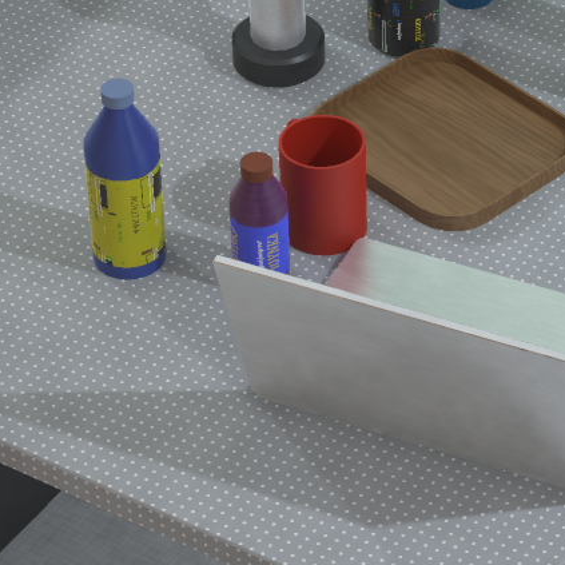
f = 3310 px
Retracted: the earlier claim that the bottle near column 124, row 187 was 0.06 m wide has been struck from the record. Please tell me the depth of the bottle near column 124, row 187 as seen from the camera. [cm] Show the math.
True size ≈ 6.7 cm
Edges: (87, 181), (160, 176)
Size in pixels = √((160 - 87)² + (181 - 176)²) = 73 px
Depth = focal length · true size / size in pixels = 3310 · 6.7 / 73 = 303.8 cm
